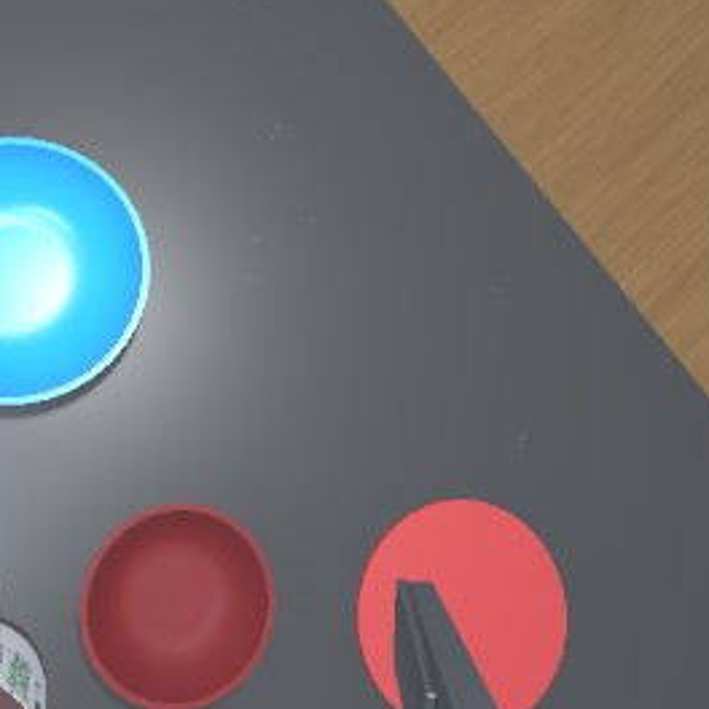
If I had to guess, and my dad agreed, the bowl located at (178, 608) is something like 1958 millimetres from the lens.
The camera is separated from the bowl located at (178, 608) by 427 millimetres.
